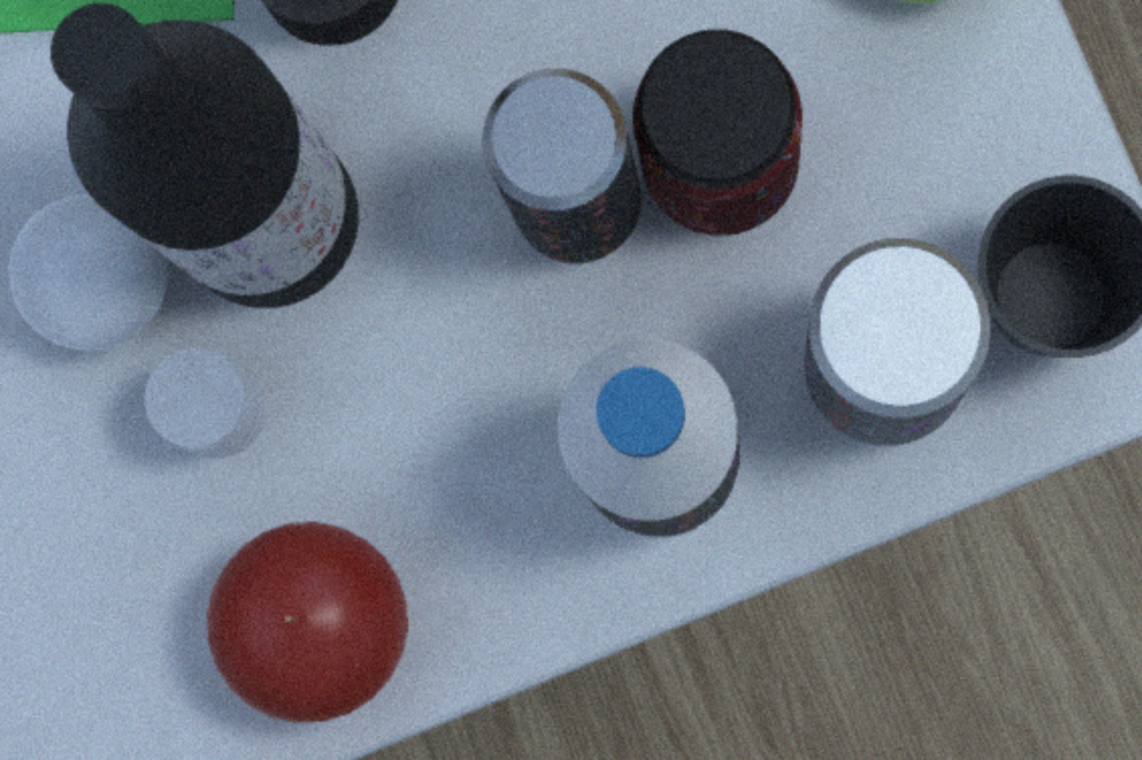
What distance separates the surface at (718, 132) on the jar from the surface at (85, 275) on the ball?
0.256 m
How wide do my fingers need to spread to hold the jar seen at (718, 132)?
0.064 m
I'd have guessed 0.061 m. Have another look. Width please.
0.064 m
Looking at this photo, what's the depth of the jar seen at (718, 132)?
1.059 m
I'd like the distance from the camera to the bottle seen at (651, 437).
0.962 m
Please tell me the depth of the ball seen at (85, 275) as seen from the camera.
1.109 m
